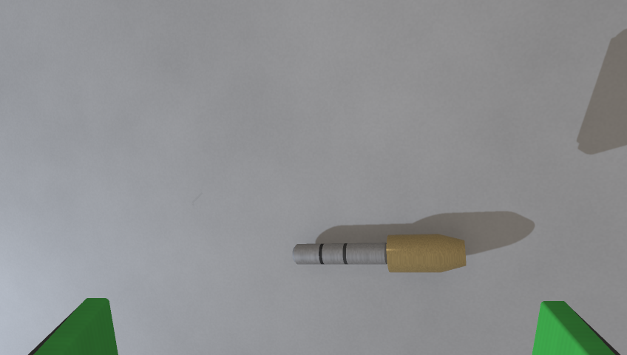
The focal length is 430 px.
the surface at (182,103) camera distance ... 14 cm
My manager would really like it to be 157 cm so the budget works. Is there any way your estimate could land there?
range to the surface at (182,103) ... 14 cm
